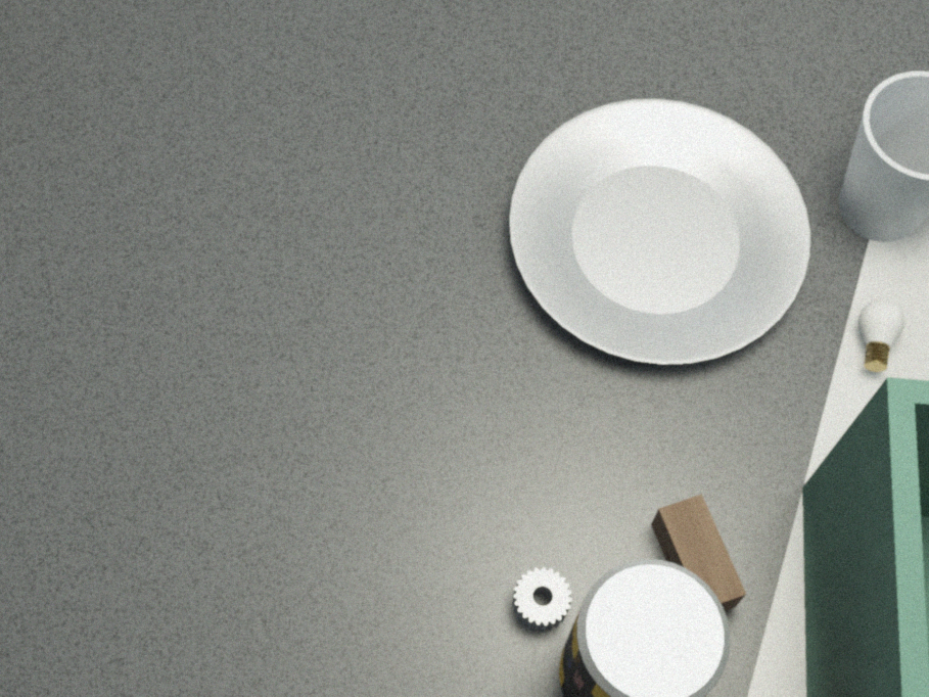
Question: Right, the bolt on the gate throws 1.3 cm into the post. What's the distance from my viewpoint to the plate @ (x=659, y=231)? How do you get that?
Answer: True size ≈ 18.3 cm
Opposite edges: (511, 231), (809, 231)
Size in pixels = 809 - 511 = 298 px
Focal length ≈ 1460 px
Depth = focal length × true size / size in pixels = 1460 × 18.3 / 298 = 89.7 cm
